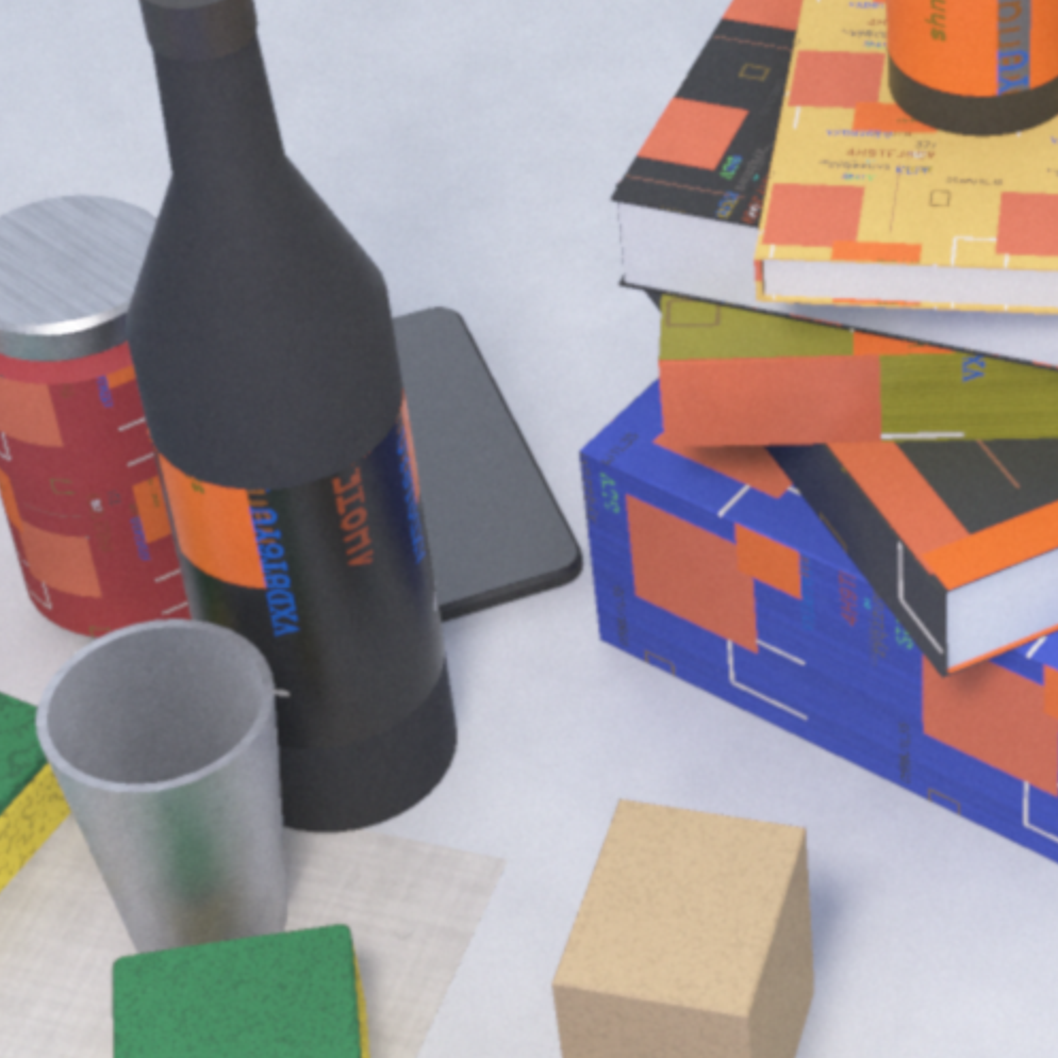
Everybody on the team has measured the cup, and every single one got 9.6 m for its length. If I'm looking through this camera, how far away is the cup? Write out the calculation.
9.6 m can't be right, so I'll go by the picture.
Real span ≈ 9.6 cm
Endpoints: (142, 625), (189, 943)
Span in the image = √((189 − 142)² + (943 − 625)²) = 321 px
Focal length ≈ 3210 px
Distance = focal length × real span / span in the image = 3210 × 9.6 / 321 = 96.0 cm
